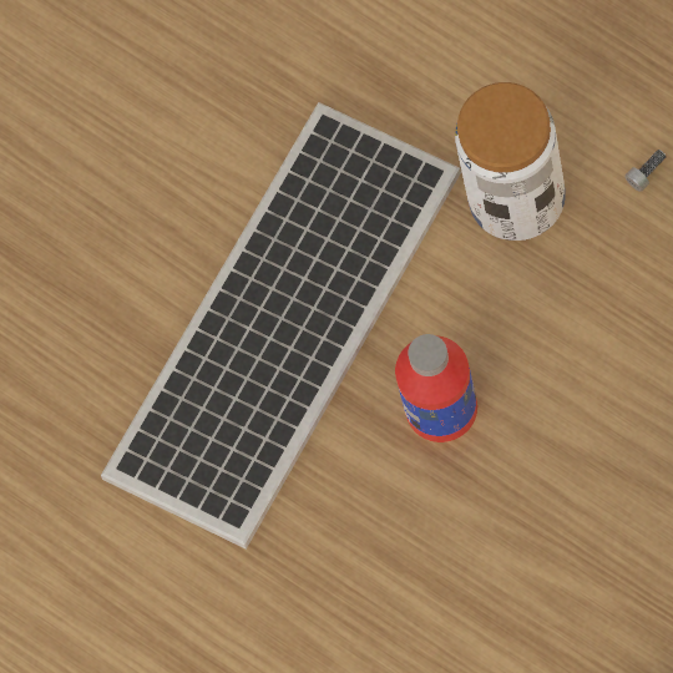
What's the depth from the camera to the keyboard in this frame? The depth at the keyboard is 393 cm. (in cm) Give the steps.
Distance ≈ 393.0 cm (given)
So the depth is 393.0 cm.
